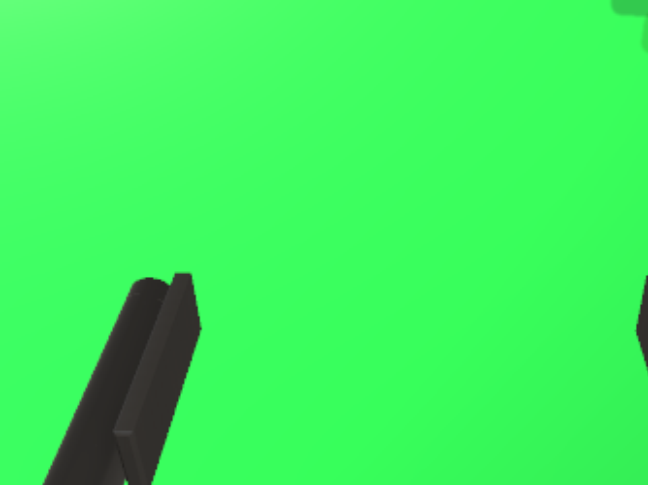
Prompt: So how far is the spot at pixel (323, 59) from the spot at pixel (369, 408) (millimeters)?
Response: ~147 millimetres

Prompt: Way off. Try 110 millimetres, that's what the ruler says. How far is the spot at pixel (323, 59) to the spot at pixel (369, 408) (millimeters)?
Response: 110 millimetres

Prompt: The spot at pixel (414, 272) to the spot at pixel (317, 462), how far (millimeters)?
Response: ~83 millimetres

